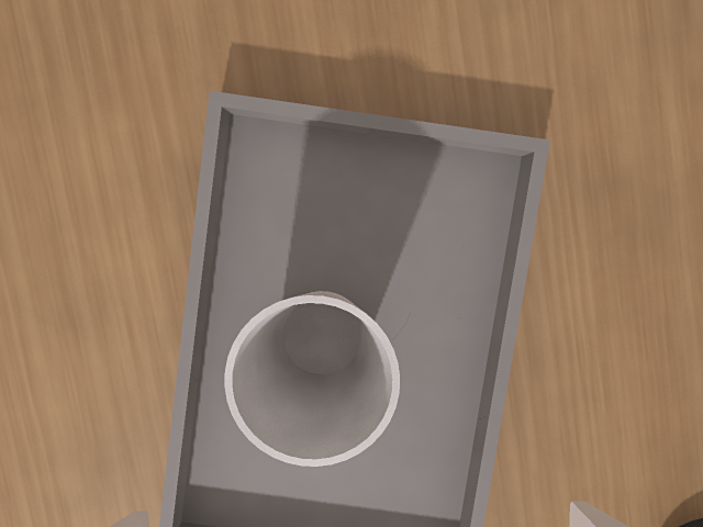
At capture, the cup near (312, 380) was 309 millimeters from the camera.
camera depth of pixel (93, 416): 328 millimeters
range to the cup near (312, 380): 309 millimeters
